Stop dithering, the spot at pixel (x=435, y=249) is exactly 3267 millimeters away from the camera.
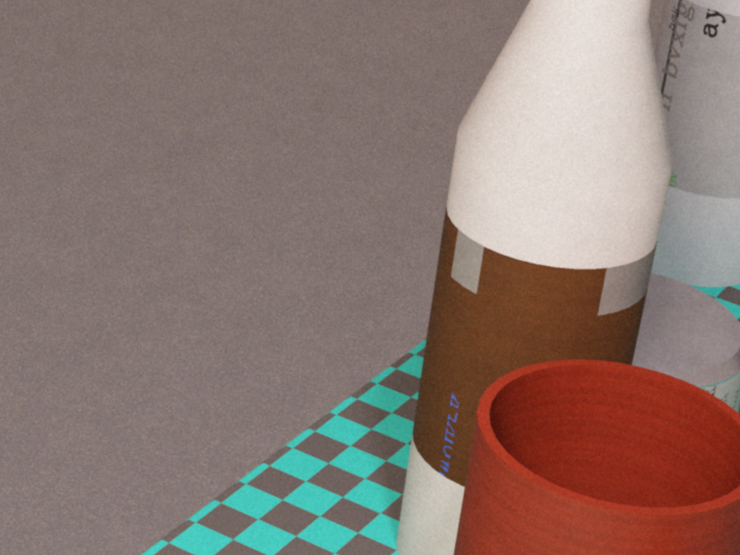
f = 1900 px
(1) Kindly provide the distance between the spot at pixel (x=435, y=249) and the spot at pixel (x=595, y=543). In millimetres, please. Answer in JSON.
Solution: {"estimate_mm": 2767}
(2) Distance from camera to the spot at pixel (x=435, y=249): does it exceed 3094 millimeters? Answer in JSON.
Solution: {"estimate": true}
